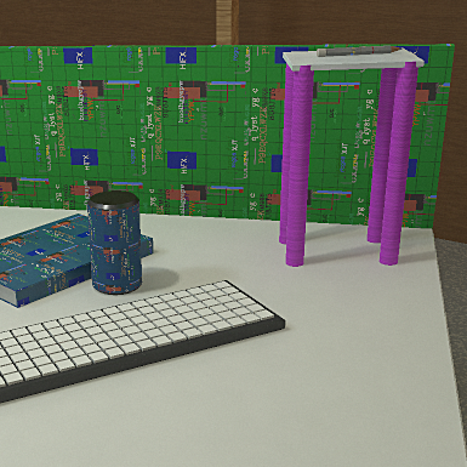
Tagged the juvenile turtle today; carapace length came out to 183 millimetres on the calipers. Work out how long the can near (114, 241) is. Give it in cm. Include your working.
Distance from the camera: about 104.8 cm
Opposite edges: (112, 190), (117, 293)
Apparent size = sqrt((117 - 112)^2 + (293 - 190)^2) = 103 px
Focal length: about 820 px
True size = distance from the camera * apparent size / focal length = 104.8 * 103 / 820 = 13.2 cm
